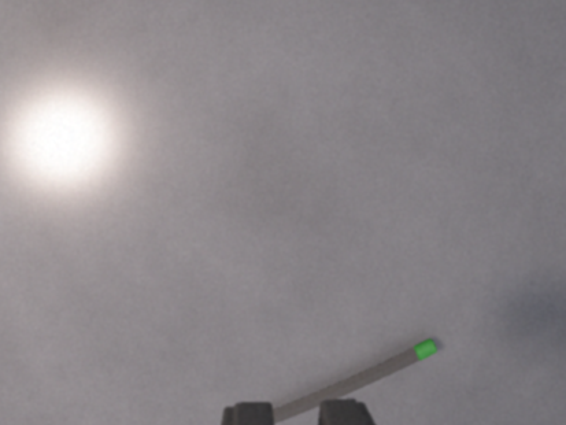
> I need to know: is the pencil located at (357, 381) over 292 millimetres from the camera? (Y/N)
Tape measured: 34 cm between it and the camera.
Y
